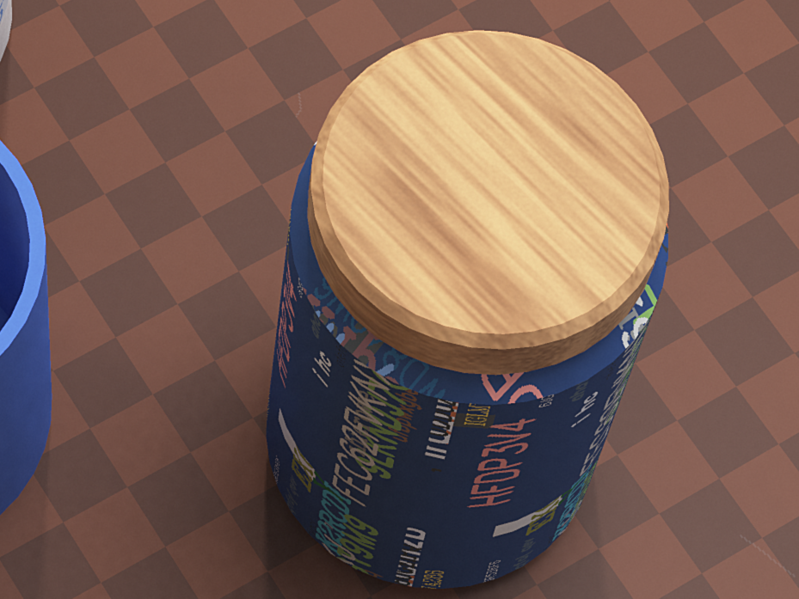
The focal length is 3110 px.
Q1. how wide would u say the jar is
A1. 6.8 centimetres

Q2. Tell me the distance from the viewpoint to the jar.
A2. 54.5 centimetres

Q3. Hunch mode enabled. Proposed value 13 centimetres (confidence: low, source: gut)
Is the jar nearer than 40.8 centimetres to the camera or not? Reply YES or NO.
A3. NO

